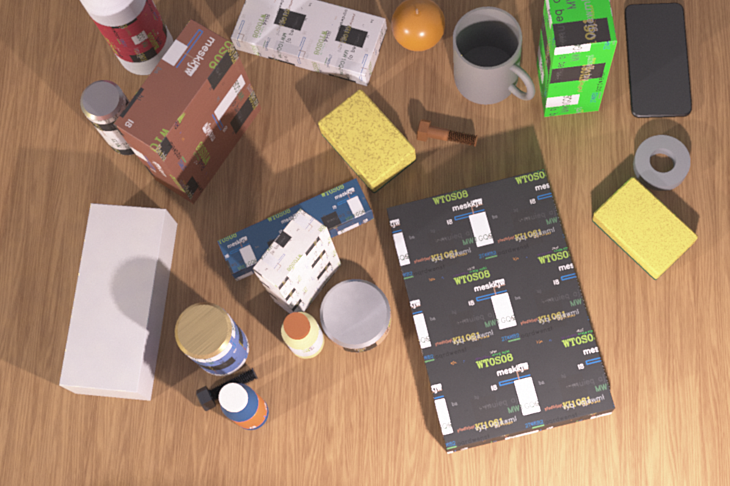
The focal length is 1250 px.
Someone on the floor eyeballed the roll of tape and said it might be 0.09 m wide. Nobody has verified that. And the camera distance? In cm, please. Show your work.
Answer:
Actual span ≈ 6.5 cm
Opposite edges: (637, 150), (685, 175)
Span in pixels = √((685 - 637)² + (175 - 150)²) = 54 px
Distance = focal length · actual span / span in pixels = 1250 · 6.5 / 54 = 150.5 cm
